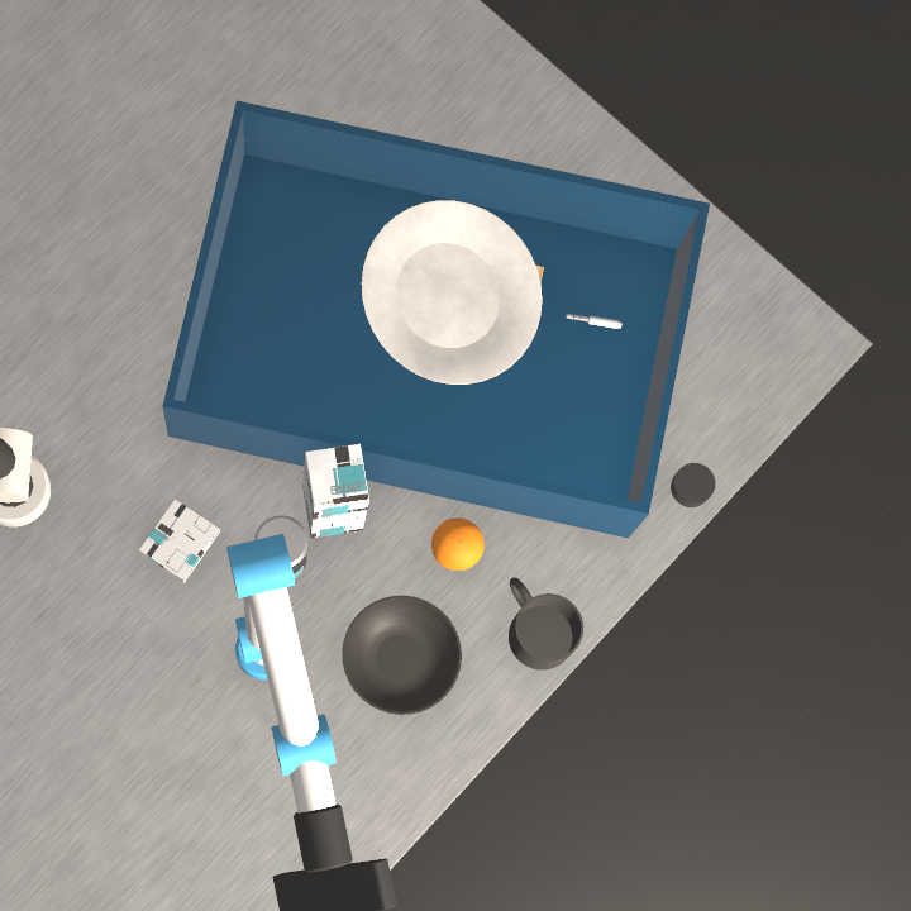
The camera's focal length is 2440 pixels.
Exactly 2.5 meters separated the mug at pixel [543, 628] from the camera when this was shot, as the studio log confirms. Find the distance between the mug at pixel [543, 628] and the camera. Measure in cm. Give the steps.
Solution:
Distance from the camera = 250.0 cm (your figure)
Answer: 250.0 cm
